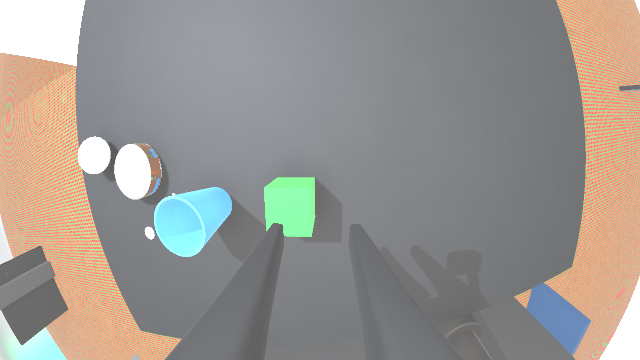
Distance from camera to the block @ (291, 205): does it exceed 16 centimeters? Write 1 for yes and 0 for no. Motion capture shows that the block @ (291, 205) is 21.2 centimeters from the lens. 1
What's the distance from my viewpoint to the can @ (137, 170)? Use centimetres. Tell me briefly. 24.4 centimeters from the camera.
